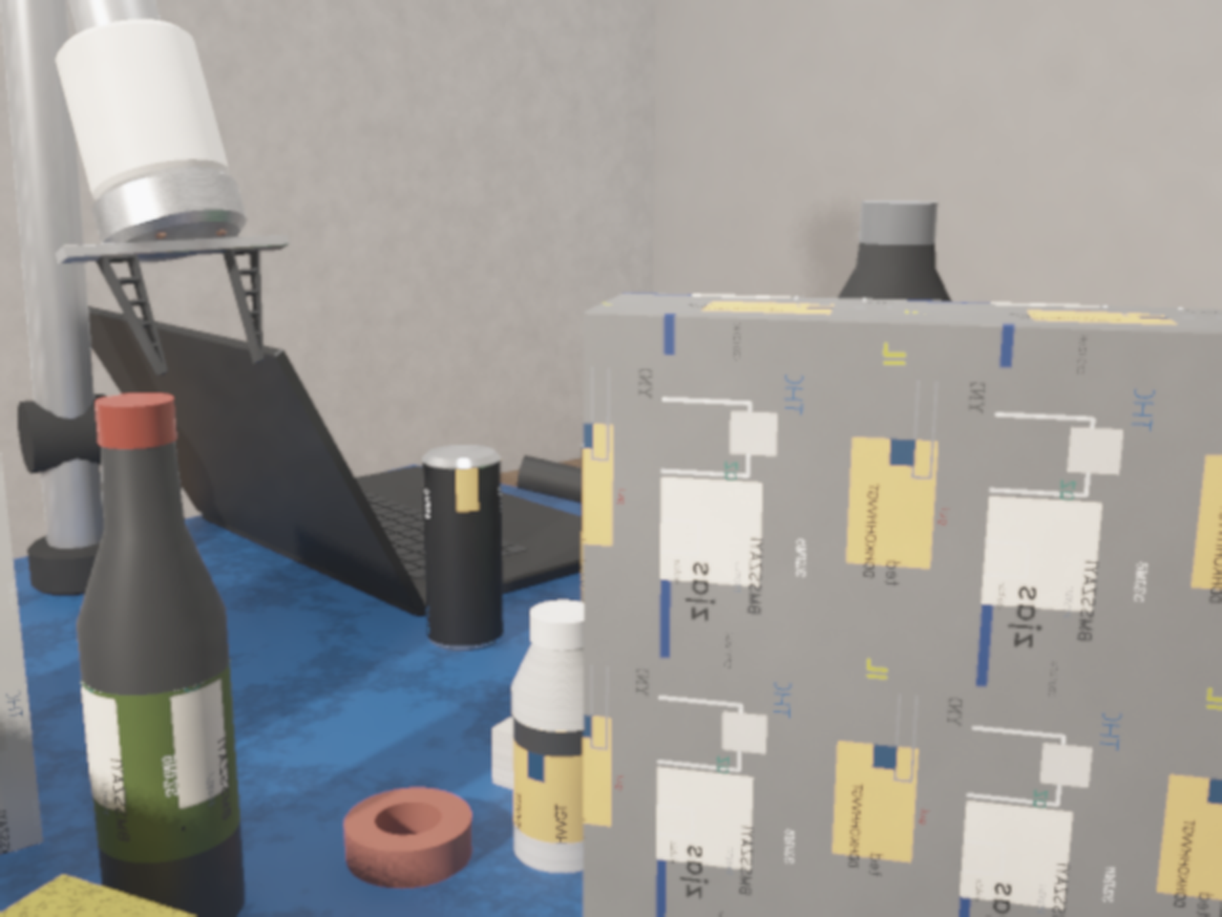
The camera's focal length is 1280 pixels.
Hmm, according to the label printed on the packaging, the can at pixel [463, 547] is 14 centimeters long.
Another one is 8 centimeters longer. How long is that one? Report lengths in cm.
22 centimeters
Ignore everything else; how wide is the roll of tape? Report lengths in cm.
~6 centimeters
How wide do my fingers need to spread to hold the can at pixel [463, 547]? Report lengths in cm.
~5 centimeters
